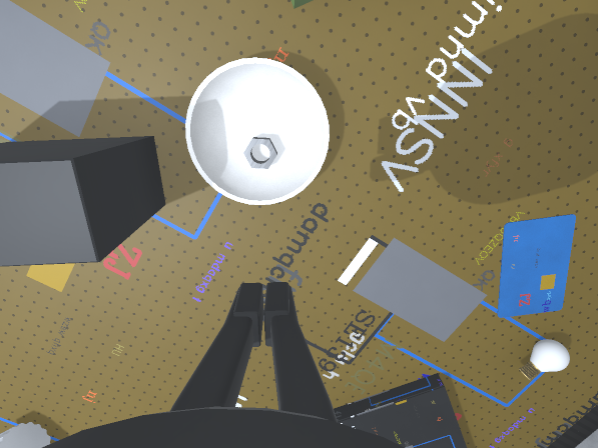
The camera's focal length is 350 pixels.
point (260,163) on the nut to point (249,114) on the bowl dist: 33 mm
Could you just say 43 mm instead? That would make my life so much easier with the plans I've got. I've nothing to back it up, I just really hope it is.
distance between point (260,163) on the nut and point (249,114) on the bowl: 33 mm
